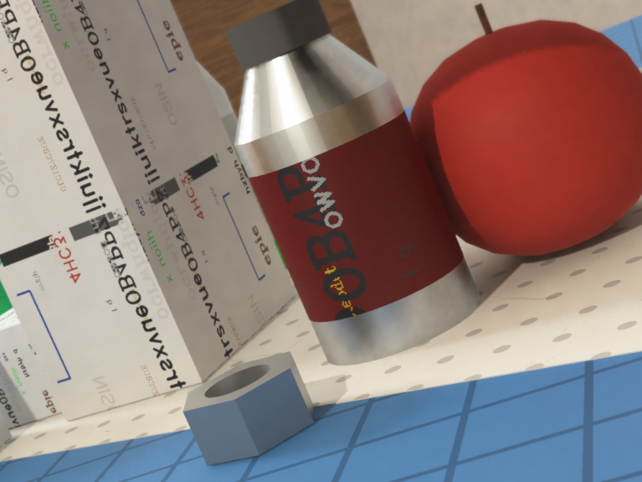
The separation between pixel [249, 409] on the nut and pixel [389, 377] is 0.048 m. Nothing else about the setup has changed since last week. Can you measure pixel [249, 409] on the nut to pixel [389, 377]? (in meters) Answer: 0.048 m
